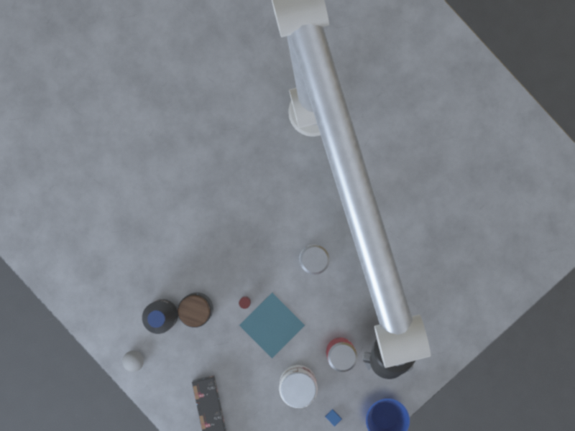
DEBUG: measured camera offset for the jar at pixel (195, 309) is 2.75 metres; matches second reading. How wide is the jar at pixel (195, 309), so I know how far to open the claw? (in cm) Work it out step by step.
Distance ≈ 275.0 cm (your figure)
Edge pixels: (182, 322), (207, 297)
Span in the image = √((207 − 182)² + (322 − 297)²) = 35 px
Focal length ≈ 1530 px
Real span = distance × span in the image ÷ focal length = 275.0 × 35 ÷ 1530 = 6.3 cm
